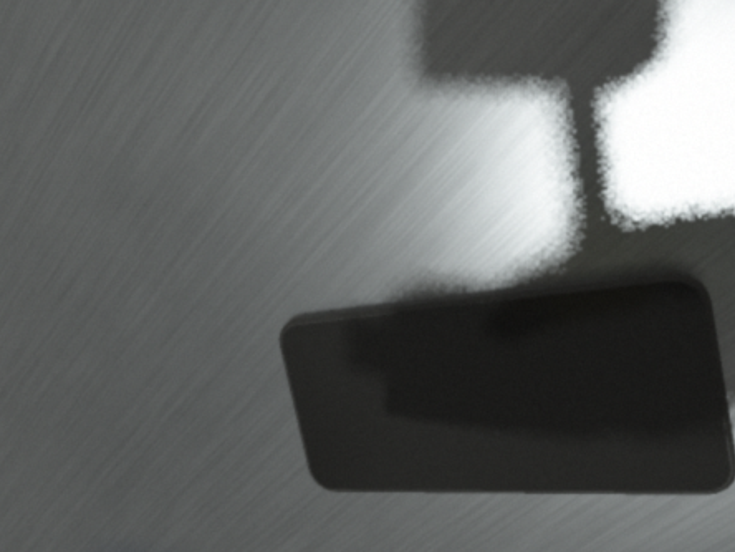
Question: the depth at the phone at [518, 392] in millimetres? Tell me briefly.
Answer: Looks like 225 millimetres.

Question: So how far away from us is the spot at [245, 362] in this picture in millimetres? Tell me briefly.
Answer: About 269 millimetres from the camera.

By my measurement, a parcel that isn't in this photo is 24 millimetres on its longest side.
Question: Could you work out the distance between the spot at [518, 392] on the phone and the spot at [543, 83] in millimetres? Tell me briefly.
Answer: Just about 97 millimetres.

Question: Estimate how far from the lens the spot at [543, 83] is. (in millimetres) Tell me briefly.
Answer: Approximately 209 millimetres.

